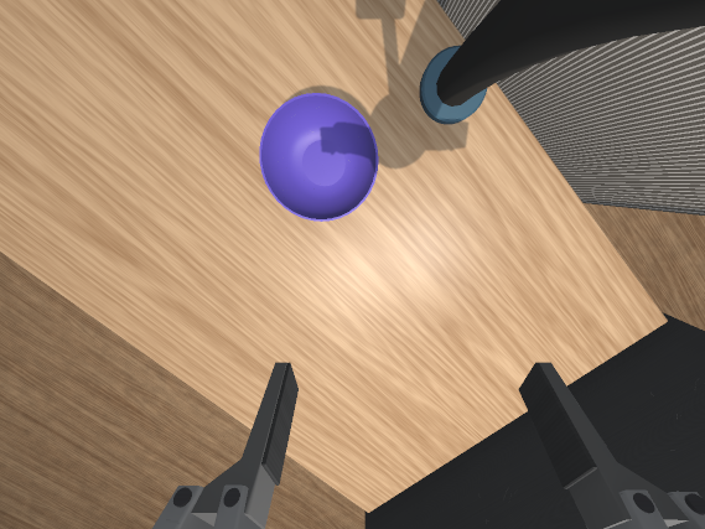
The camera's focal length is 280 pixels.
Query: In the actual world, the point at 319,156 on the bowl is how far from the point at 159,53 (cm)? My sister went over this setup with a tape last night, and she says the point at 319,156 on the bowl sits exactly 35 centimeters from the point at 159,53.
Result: 35
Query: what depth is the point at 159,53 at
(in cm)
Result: 55
